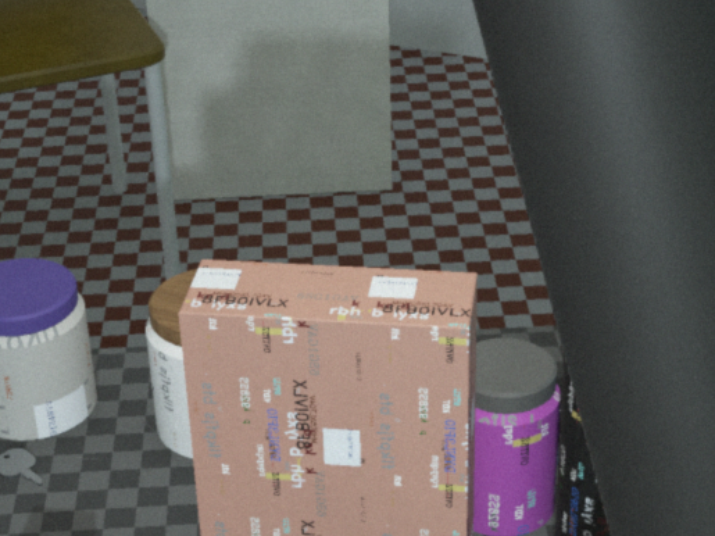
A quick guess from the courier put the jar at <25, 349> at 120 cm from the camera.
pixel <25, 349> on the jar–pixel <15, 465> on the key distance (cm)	7.9
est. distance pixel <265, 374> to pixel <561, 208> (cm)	37.7
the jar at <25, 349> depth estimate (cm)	103.1
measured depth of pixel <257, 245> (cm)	307.9
